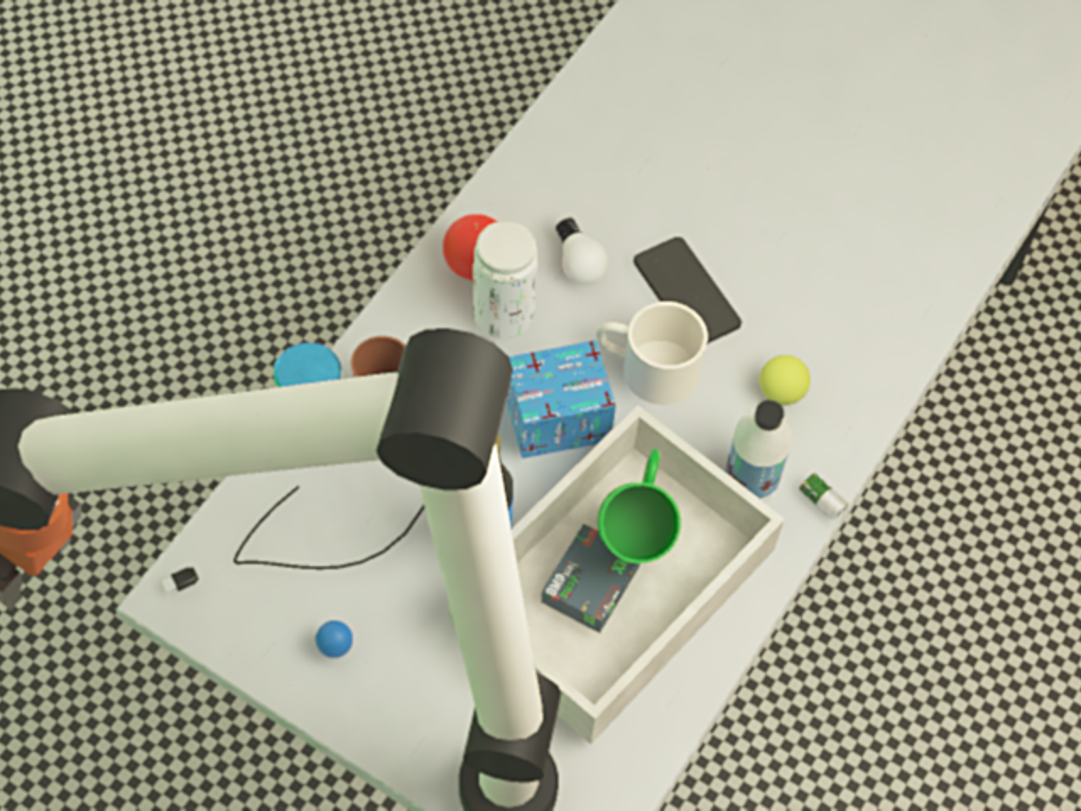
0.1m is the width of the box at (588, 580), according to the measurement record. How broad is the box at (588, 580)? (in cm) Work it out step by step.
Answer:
True size: about 10.0 cm (as stated)
Answer: 10.0 cm
